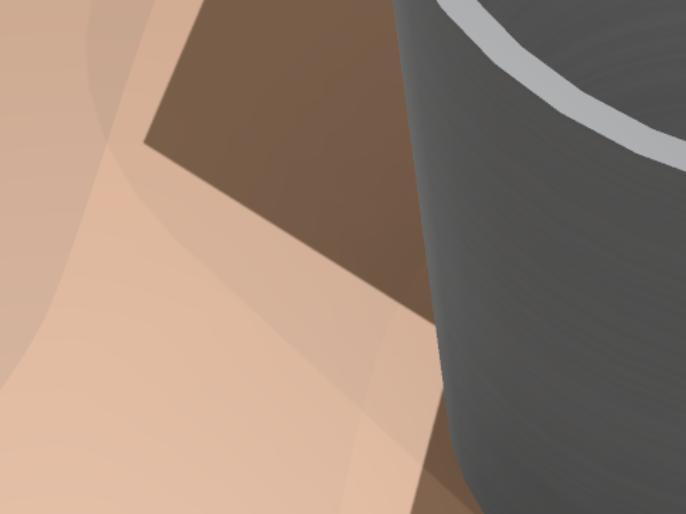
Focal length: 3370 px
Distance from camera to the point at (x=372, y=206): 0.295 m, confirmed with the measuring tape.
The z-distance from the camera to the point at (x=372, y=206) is 0.295 m.
